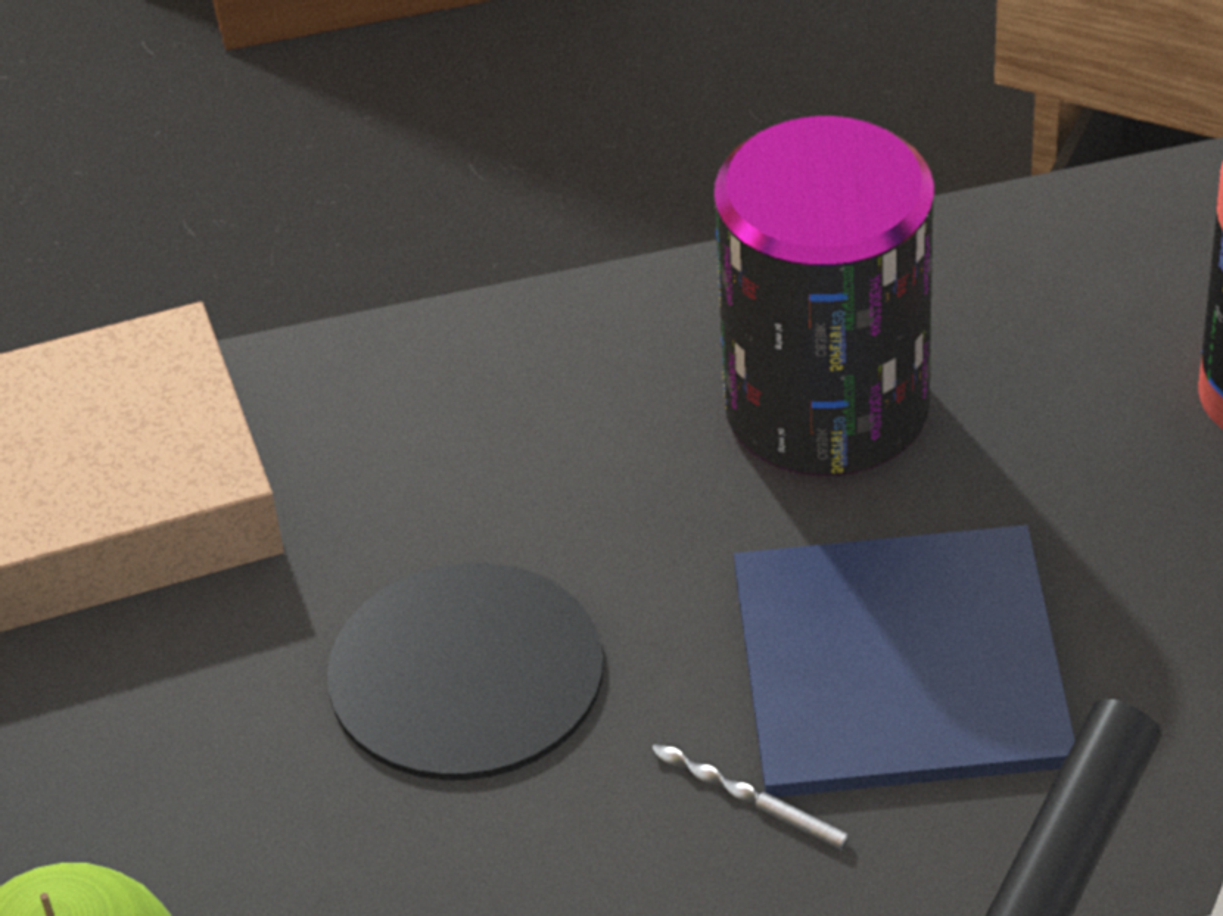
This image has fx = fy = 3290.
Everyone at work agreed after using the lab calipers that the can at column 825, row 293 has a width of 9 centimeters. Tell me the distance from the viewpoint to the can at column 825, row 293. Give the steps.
Actual span = 9.0 cm (as stated)
Edge pixels: (719, 296), (930, 296)
Apparent span = 930 - 719 = 211 px
Depth = focal length · actual span / apparent span = 3290 · 9.0 / 211 = 140.3 cm
